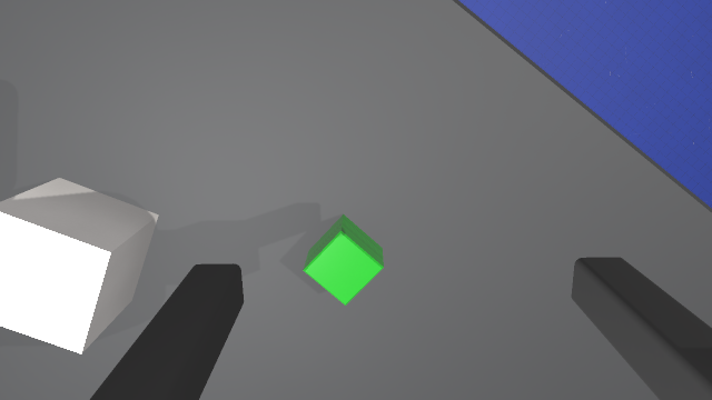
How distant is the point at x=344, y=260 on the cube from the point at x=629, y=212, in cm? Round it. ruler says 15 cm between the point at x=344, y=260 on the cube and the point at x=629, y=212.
15
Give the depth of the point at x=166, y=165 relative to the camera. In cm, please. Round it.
27
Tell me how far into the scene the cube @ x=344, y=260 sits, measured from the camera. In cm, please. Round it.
25
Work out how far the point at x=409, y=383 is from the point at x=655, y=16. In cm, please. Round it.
80
